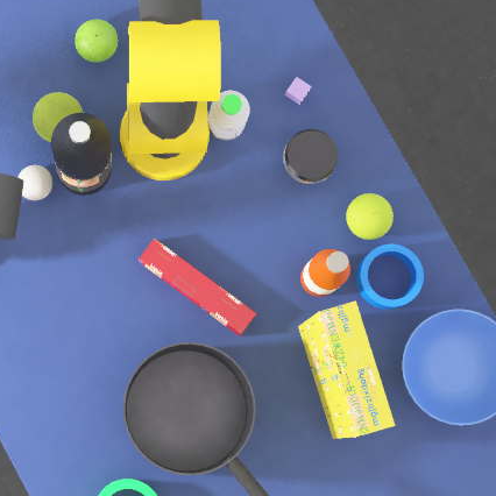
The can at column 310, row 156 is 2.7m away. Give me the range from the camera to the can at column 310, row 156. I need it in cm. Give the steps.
Distance from the camera = 270.0 cm (your figure)
So the depth is 270.0 cm.
